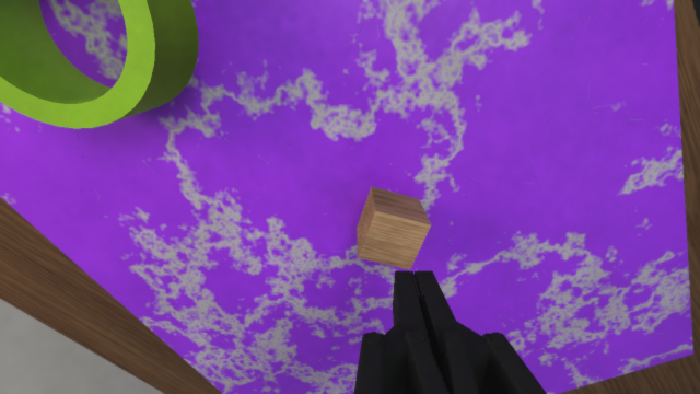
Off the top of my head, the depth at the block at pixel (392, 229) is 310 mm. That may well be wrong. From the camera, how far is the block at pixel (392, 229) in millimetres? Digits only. 203
